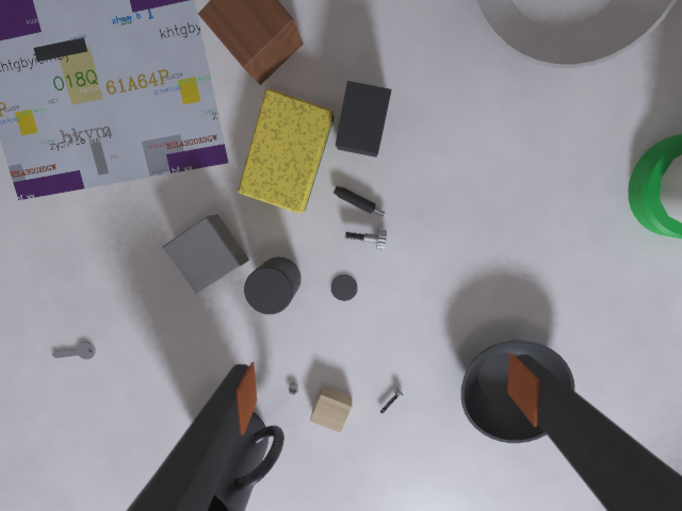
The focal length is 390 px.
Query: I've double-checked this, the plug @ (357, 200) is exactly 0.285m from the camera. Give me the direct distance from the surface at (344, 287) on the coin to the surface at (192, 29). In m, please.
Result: about 0.22m
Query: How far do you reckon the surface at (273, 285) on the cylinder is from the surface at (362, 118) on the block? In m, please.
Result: about 0.127m
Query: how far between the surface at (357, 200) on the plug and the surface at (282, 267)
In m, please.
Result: about 0.074m
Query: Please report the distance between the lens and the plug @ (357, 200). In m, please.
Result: 0.285m
